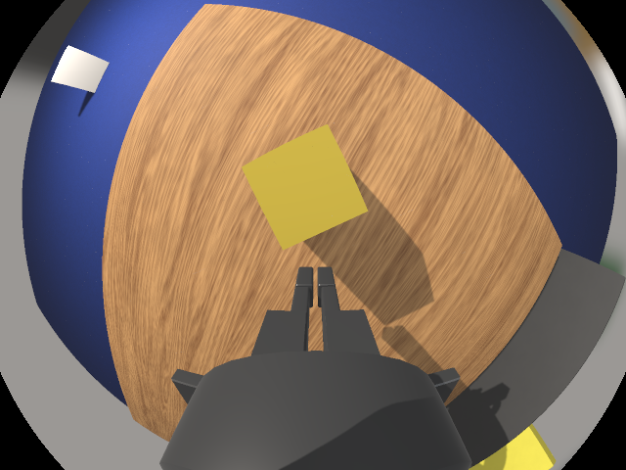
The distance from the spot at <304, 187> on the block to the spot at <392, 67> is 172 mm.
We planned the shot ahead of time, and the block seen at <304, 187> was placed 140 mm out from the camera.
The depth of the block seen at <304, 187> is 140 mm.
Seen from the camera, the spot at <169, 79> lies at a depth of 172 mm.
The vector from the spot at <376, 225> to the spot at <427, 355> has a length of 229 mm.
